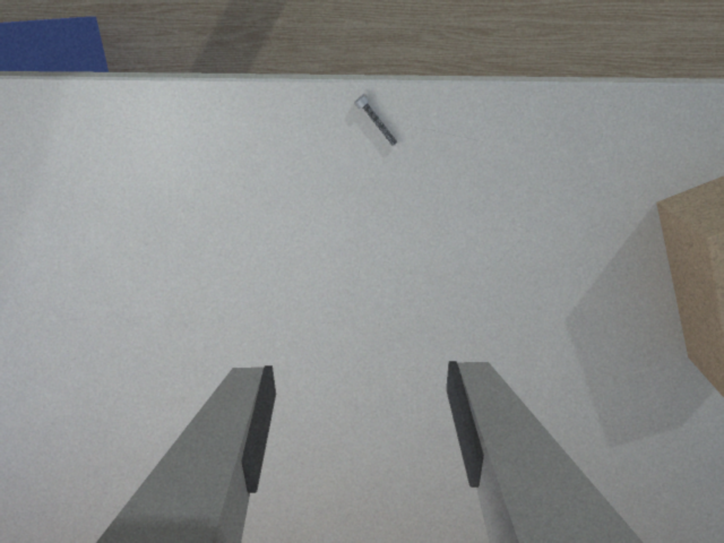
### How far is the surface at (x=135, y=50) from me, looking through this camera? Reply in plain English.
The surface at (x=135, y=50) sits 117.6 centimeters from the camera.

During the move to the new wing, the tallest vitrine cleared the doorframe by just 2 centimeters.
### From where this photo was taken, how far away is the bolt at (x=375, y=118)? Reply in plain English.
The camera is separated from the bolt at (x=375, y=118) by 37.6 centimeters.

